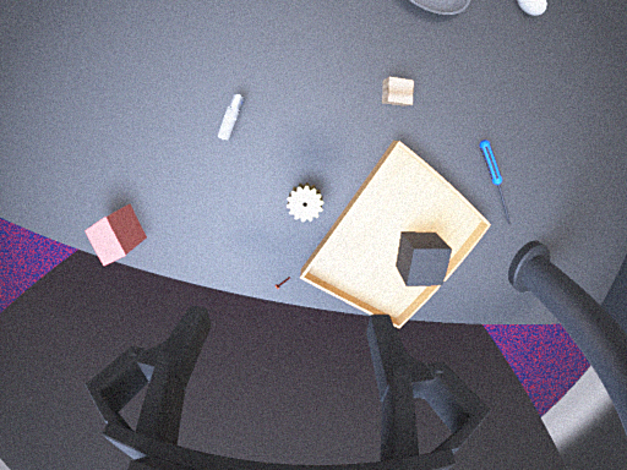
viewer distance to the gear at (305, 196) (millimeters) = 269
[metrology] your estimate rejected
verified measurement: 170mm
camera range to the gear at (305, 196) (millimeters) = 170
